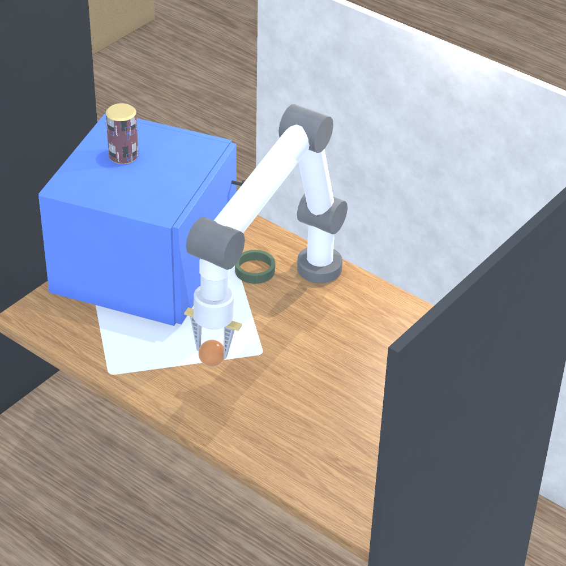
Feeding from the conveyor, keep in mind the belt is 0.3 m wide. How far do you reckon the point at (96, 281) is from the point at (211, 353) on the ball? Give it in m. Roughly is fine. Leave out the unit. 0.4
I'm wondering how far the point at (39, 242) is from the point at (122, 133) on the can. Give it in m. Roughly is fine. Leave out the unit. 0.7
